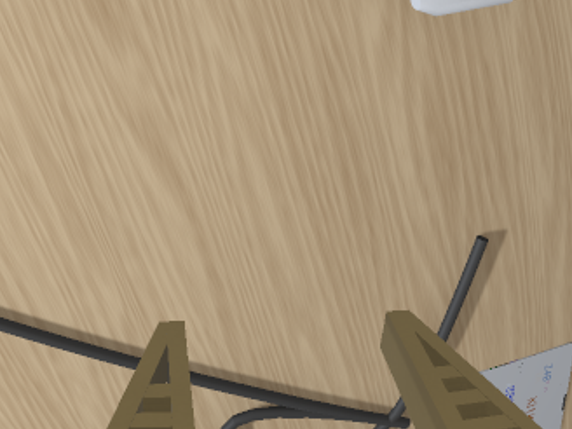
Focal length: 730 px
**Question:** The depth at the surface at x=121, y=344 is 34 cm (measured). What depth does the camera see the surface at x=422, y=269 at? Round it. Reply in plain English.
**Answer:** Seen from the camera, the surface at x=422, y=269 lies at a depth of 36 cm.

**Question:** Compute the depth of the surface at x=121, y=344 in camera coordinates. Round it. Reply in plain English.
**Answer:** The camera sees the surface at x=121, y=344 at a depth of 34 cm.

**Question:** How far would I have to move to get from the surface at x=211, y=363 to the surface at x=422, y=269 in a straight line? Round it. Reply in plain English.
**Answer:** Measured in 3D, the distance from the surface at x=211, y=363 to the surface at x=422, y=269 is 11 cm.

